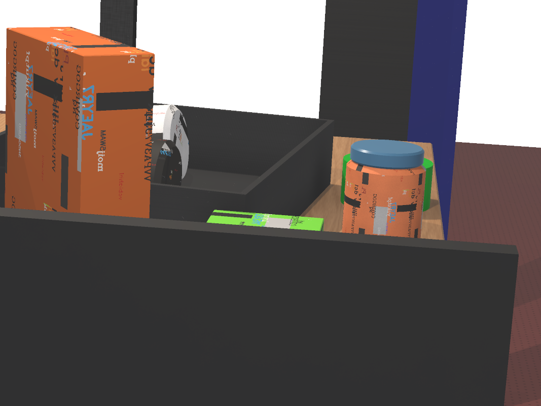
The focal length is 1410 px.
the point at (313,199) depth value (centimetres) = 155
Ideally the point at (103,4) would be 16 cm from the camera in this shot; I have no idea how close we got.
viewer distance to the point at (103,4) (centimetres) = 408
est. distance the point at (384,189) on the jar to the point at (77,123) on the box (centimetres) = 35
